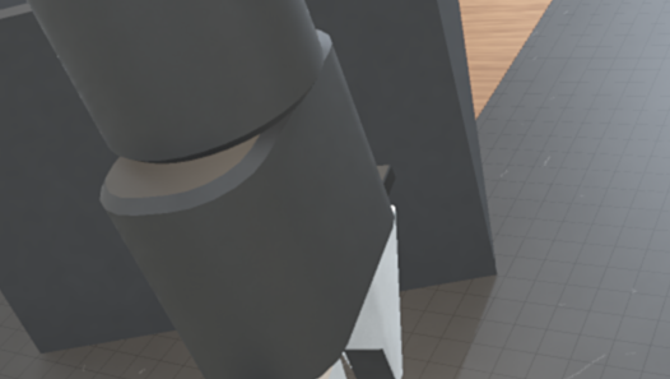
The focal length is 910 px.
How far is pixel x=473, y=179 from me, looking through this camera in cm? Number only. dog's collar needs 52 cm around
50.2
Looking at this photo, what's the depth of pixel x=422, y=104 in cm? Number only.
47.7
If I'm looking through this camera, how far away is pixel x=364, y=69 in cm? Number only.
46.8
